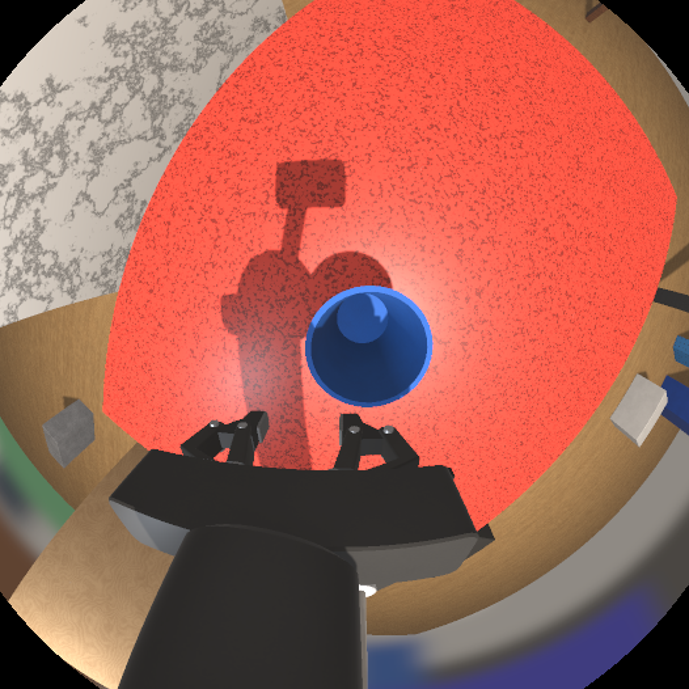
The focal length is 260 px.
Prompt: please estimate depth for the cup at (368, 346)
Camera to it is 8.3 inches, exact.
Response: 8.3 inches.

